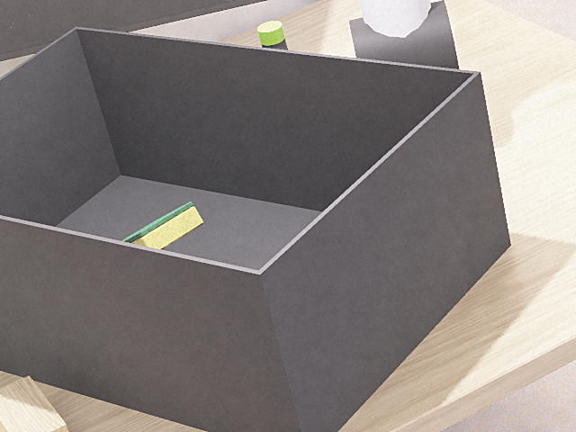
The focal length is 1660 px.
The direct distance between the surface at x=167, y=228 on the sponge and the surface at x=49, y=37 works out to 0.5m.
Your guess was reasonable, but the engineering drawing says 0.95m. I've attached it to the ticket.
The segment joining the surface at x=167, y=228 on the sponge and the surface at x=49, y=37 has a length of 0.95m.
